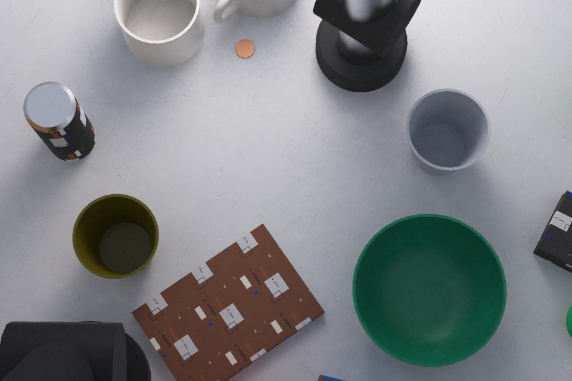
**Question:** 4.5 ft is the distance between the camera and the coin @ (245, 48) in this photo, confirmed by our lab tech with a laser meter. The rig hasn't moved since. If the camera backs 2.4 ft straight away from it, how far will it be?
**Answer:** 6.9 ft

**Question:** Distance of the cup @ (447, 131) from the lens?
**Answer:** about 4.4 ft

